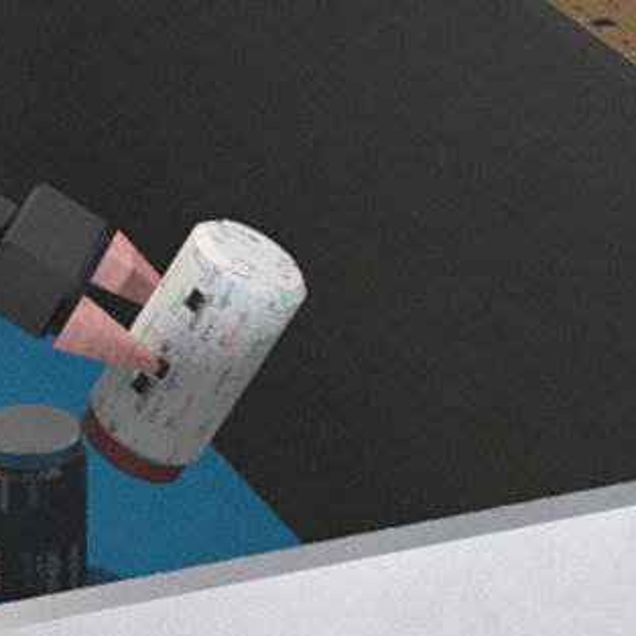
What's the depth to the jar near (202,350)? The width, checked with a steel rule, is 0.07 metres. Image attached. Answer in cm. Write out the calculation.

Actual size = 7.0 cm, as given
Edges: (139, 319), (245, 387)
Size in the image = sqrt((245 - 139)^2 + (387 - 319)^2) = 126 px
Focal length ≈ 3910 px
Depth = focal length * actual size / size in the image = 3910 * 7.0 / 126 = 217.2 cm
